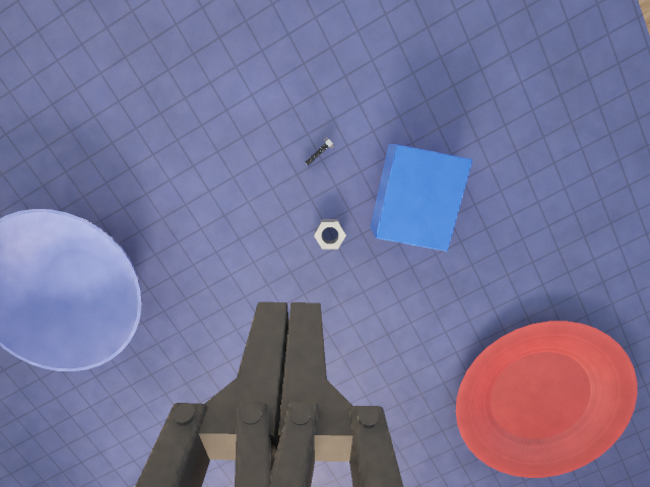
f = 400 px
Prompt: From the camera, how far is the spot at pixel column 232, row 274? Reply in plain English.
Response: That's 39.3 cm.

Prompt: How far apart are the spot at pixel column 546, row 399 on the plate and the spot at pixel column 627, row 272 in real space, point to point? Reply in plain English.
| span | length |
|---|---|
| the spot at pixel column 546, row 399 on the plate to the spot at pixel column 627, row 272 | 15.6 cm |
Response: That's given as 15.6 cm.

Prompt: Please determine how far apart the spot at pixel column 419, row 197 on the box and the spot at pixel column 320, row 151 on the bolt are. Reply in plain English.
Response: 10 cm

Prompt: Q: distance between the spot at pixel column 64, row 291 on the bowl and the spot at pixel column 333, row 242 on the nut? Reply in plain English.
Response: I get 27.5 cm.

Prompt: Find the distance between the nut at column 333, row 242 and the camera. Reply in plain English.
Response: Depth: 38.2 cm.

